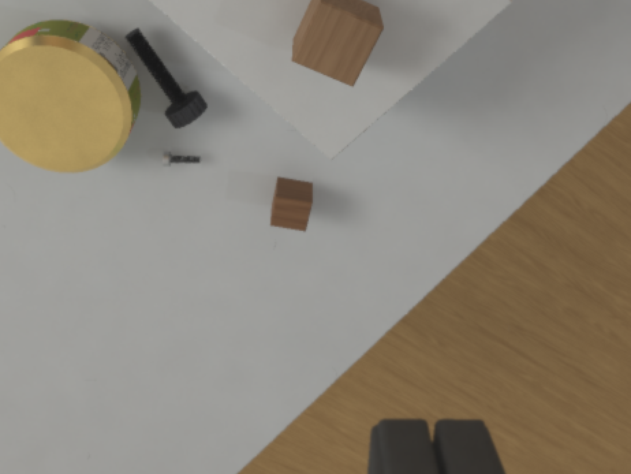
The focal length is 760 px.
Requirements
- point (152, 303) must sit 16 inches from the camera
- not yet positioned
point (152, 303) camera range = 21.2 inches
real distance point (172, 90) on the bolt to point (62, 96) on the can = 2.4 inches
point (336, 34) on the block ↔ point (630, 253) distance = 51.5 inches
